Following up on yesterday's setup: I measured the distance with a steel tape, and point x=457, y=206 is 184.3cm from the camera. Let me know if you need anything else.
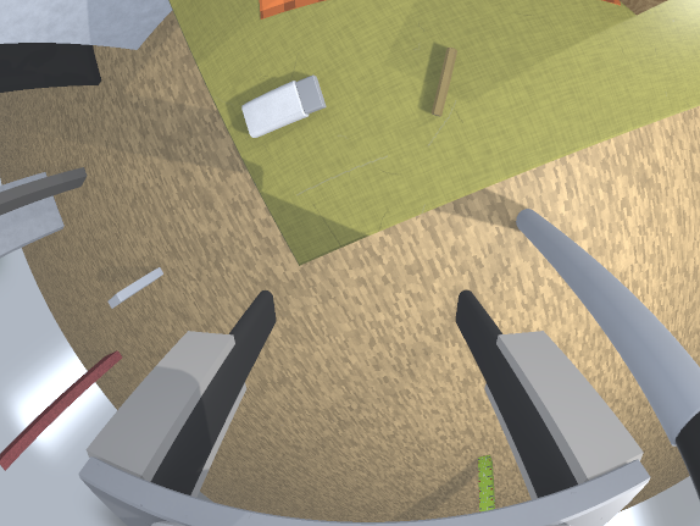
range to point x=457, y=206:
184.3cm.
